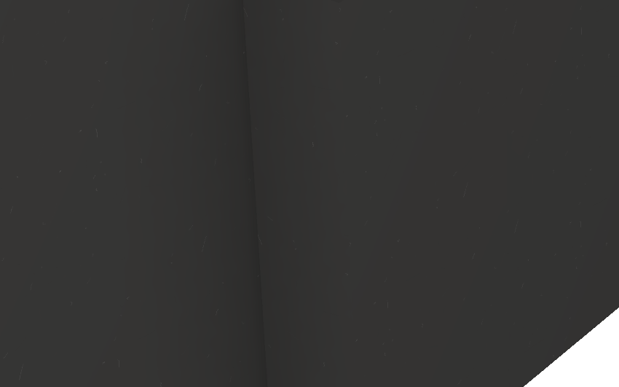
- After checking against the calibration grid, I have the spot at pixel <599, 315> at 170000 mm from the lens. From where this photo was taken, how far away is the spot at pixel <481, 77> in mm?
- approx. 644 mm
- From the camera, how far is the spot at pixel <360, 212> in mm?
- approx. 624 mm
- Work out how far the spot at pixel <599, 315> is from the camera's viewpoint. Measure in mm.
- 170000 mm can't be right. It looks like about 779 mm.
